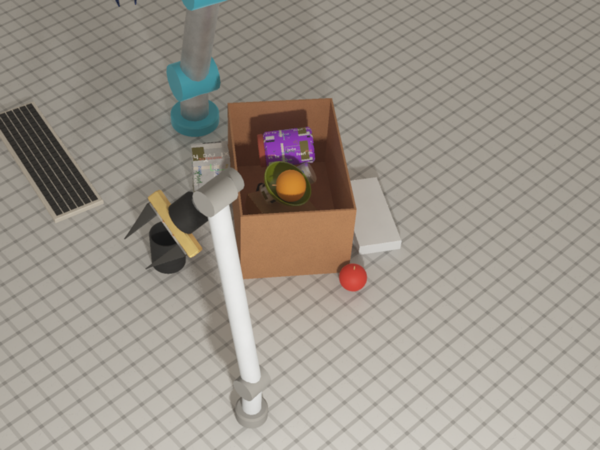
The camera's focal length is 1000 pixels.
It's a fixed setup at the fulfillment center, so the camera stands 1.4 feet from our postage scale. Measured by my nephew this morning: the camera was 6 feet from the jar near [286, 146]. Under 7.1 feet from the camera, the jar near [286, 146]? yes
